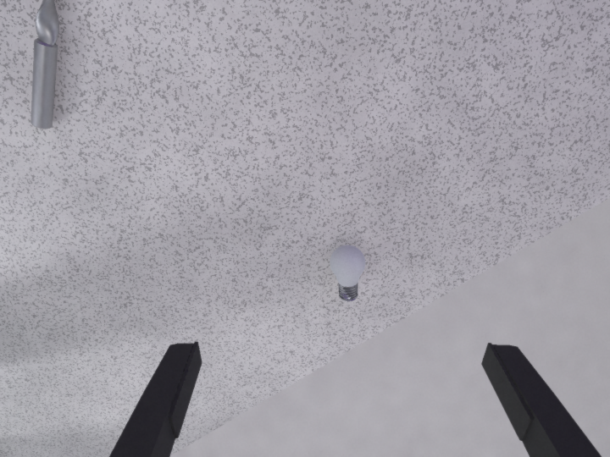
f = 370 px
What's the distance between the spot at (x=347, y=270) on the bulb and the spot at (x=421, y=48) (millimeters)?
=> 115
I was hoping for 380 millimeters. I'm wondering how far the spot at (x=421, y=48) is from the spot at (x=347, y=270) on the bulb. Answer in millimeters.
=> 115
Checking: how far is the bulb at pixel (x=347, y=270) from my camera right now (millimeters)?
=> 207
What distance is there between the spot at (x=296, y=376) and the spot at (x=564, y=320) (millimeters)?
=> 1197
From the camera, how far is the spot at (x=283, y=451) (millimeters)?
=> 1475
